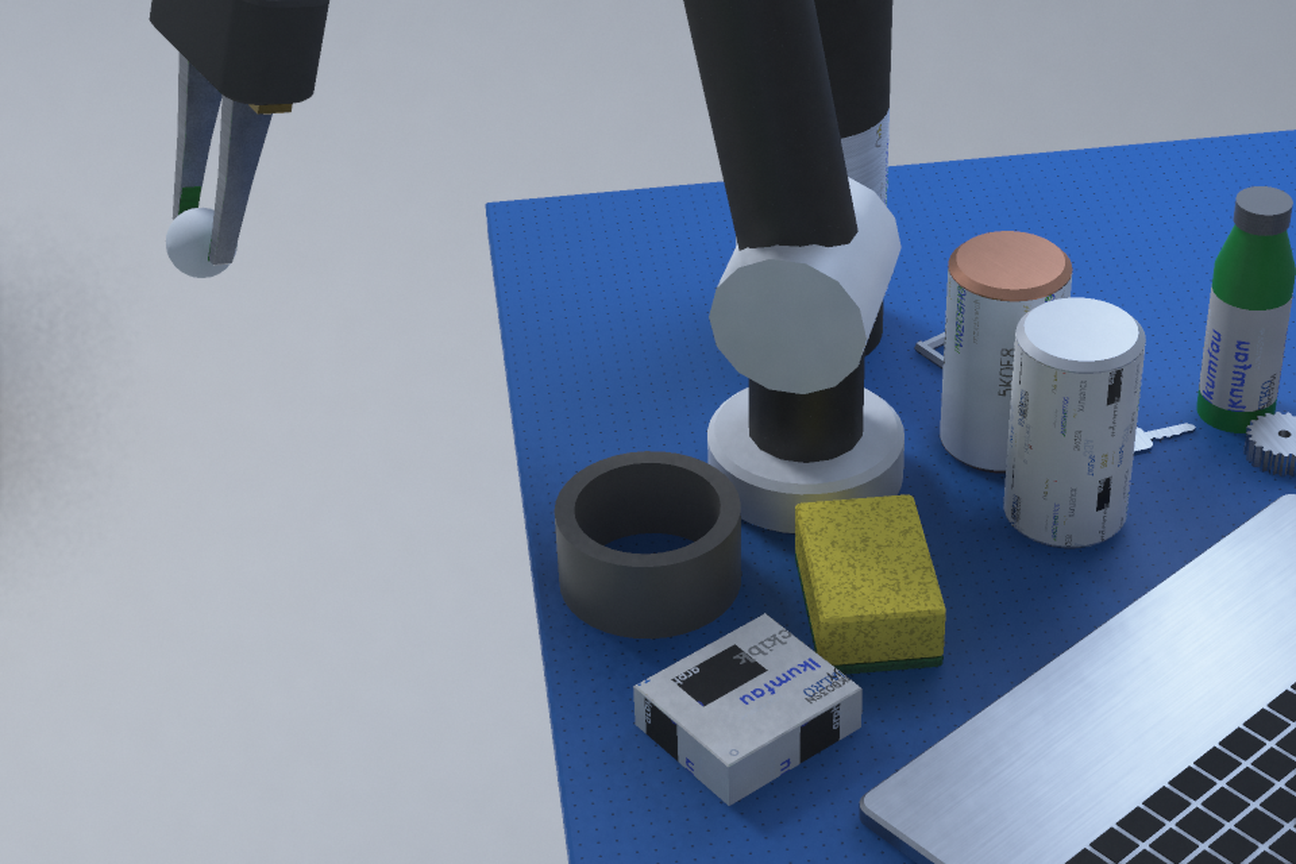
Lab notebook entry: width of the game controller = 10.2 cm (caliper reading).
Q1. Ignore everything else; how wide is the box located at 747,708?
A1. About 8.9 cm.

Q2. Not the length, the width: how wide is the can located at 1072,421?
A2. About 6.5 cm.

